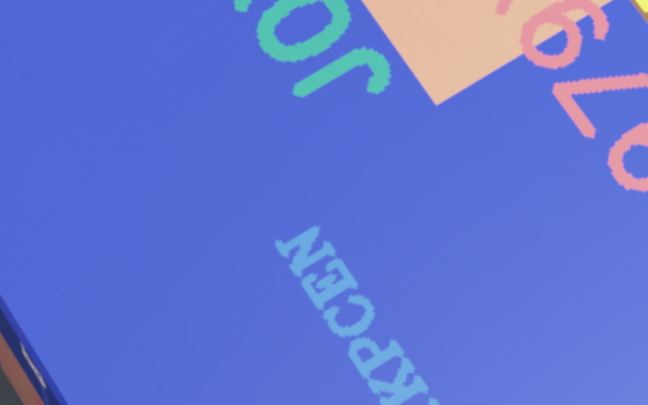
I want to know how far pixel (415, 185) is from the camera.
11 in.
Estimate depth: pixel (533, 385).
11 in.
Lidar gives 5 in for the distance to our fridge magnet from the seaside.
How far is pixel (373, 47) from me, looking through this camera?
11 in.
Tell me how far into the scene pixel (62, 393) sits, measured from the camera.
11 in.
